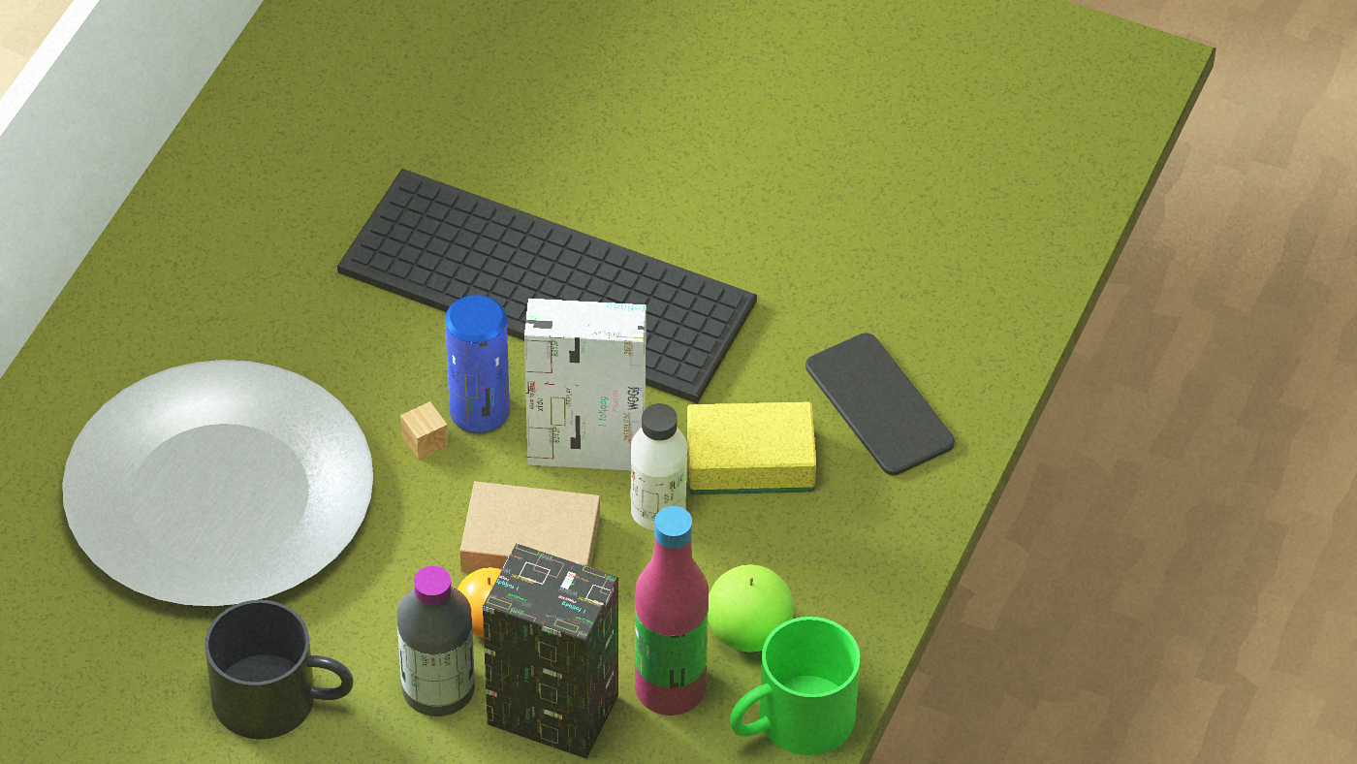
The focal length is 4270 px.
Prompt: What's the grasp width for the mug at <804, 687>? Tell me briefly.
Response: Just about 0.08 m.

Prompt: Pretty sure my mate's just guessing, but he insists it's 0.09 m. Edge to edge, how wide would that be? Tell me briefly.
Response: Something like 0.08 m.

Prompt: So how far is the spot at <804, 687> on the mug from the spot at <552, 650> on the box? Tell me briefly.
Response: My estimate is 0.26 m.

